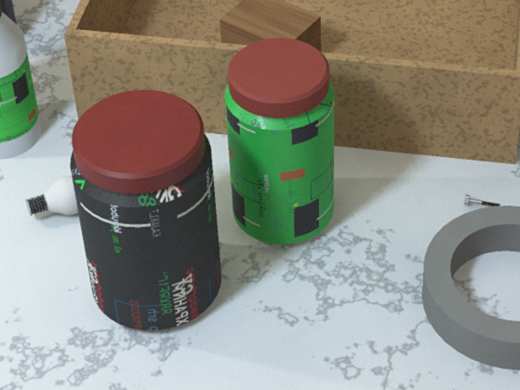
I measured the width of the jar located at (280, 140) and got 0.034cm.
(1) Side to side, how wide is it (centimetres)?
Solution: Roughly 6.2cm. The 0.034cm figure must have the wrong number or unit.
